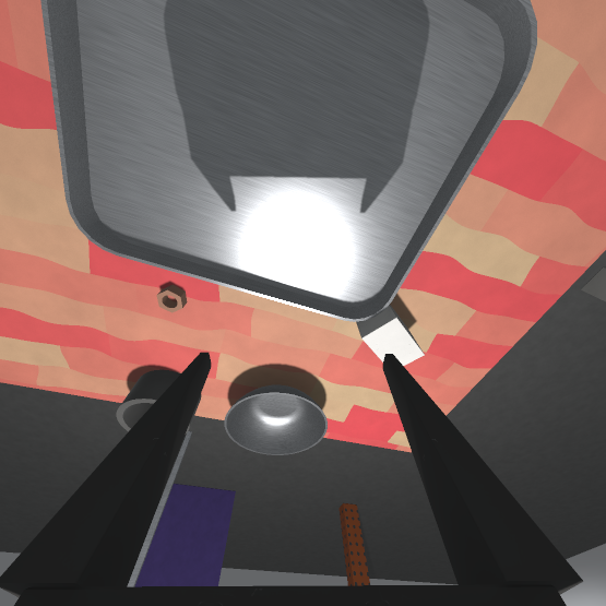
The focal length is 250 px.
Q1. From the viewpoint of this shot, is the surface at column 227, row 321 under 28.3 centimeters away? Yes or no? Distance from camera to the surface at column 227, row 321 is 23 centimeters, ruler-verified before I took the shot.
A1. Yes

